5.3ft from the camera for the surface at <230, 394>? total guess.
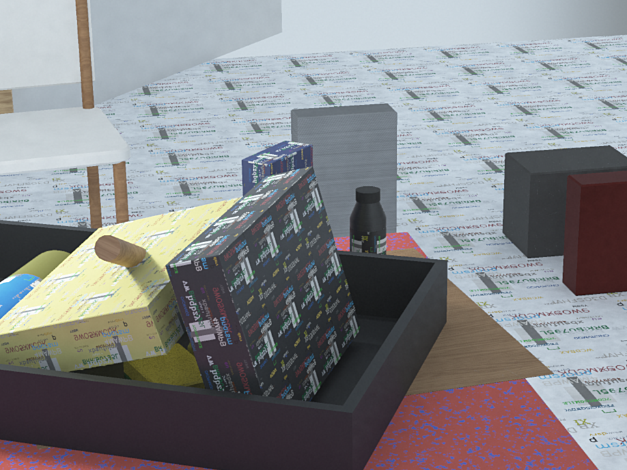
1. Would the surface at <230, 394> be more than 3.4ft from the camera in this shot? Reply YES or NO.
YES
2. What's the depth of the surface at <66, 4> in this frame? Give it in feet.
I'd estimate 11.1ft.
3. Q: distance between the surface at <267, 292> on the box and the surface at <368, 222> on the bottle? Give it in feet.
It's about 1.3ft.
